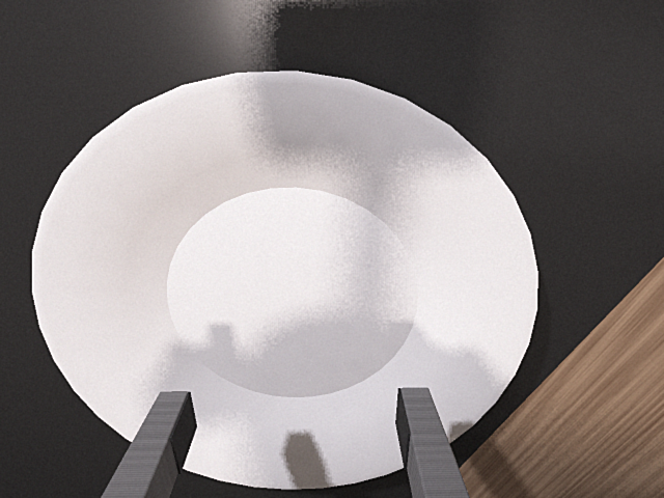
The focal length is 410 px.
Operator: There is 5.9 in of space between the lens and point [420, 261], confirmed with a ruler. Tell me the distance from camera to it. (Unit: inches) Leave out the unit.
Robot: 5.9
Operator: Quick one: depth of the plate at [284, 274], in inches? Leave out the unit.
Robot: 6
